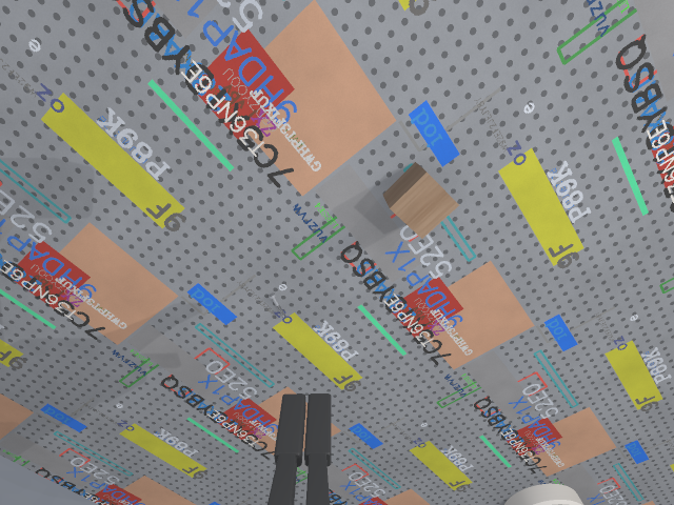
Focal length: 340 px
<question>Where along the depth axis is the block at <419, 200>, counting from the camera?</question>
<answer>21.1 centimetres.</answer>
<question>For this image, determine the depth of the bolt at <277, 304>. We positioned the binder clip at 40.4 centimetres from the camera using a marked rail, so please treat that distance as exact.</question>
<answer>27.5 centimetres.</answer>
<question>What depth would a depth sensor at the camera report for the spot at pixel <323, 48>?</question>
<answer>20.1 centimetres.</answer>
